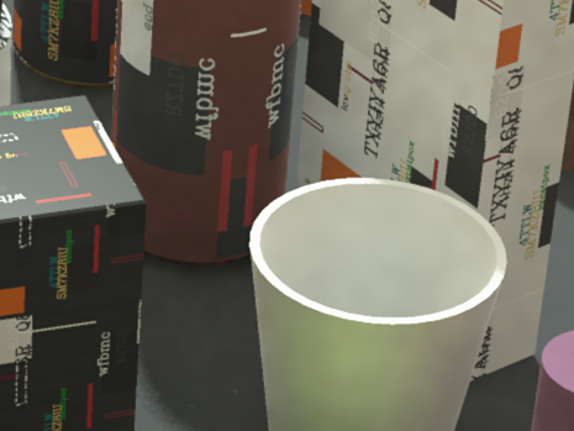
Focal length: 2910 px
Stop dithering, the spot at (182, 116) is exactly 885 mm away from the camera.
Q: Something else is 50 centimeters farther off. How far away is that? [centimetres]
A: 138.5 centimeters
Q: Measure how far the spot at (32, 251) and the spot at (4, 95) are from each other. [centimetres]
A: 12.8 centimeters
